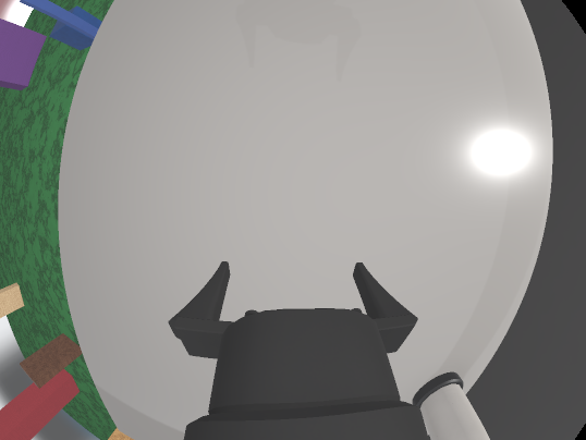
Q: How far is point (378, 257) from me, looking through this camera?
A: I'd estimate 22 centimetres.
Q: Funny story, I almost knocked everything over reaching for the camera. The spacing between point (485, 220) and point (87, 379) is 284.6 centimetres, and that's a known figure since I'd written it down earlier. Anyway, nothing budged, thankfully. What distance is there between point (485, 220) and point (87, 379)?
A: From what you told me, 284.6 centimetres.
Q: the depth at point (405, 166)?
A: Depth: 20.6 centimetres.
